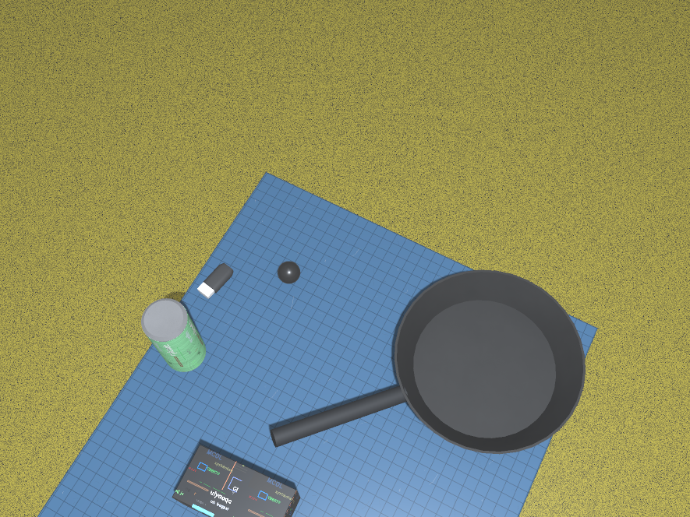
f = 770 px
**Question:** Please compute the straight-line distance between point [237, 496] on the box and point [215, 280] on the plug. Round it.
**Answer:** 12 in

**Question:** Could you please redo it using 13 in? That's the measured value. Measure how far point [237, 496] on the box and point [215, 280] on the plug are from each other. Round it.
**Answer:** 13 in

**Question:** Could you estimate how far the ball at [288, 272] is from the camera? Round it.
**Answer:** 45 in

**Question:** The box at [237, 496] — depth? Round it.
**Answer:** 38 in

